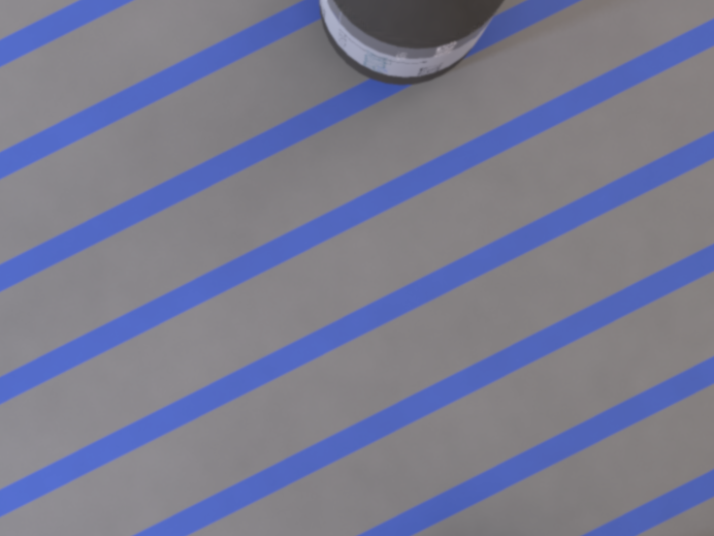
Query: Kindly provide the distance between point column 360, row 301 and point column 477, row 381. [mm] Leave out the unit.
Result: 64
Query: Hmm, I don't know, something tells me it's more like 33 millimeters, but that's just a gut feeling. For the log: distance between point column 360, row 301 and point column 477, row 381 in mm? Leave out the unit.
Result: 64
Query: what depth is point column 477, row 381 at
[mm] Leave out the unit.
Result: 939
